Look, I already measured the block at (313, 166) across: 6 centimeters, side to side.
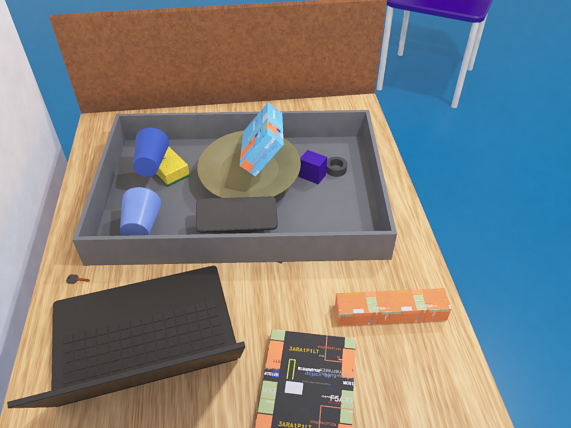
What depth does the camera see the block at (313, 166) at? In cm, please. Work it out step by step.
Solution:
True span = 6.0 cm, as given
Edges: (300, 162), (326, 171)
Apparent span = sqrt((326 - 300)^2 + (171 - 162)^2) = 28 px
Focal length: about 530 px
Depth = focal length * true span / apparent span = 530 * 6.0 / 28 = 113.6 cm
